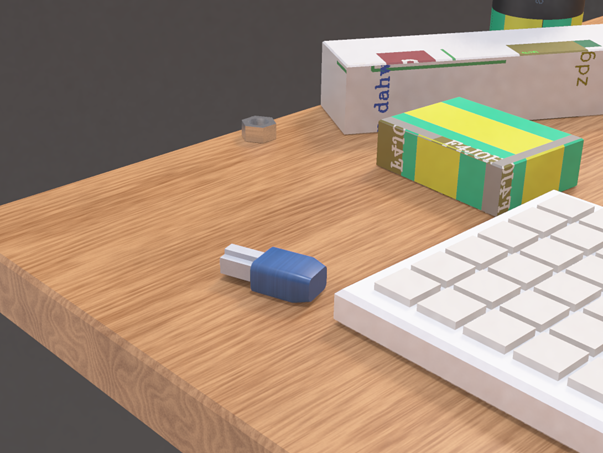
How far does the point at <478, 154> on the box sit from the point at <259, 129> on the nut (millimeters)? 121 mm.
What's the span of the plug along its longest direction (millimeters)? 41 mm.
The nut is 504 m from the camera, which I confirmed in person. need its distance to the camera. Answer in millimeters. 504 m can't be right. It looks like about 504 mm.
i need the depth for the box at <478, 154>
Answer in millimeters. 429 mm.
